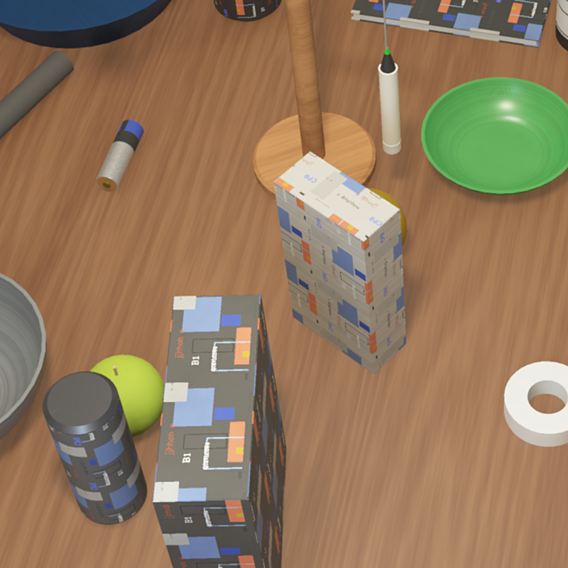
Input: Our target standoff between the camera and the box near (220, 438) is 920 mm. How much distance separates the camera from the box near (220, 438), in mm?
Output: Relative to the camera, the box near (220, 438) sits at a depth of 988 mm.
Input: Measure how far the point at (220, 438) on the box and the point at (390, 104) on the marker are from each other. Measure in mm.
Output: Going straight from the point at (220, 438) on the box to the point at (390, 104) on the marker covers 377 mm.
